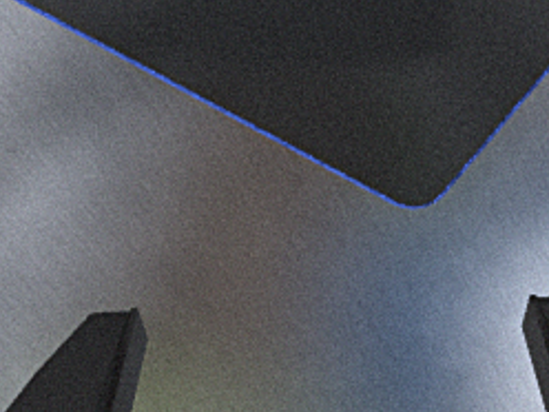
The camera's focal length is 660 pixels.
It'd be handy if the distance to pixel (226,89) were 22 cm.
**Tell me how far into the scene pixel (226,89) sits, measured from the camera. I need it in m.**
0.163

